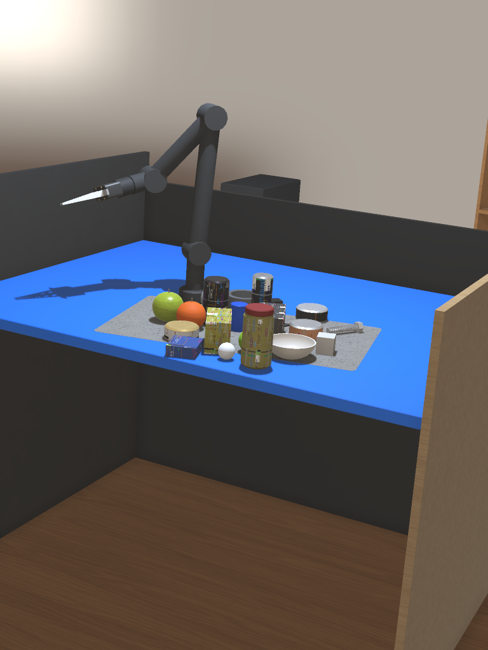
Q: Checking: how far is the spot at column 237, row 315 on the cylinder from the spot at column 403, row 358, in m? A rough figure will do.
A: about 0.4m
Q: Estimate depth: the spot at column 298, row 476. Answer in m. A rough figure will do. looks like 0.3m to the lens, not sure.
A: about 3.6m
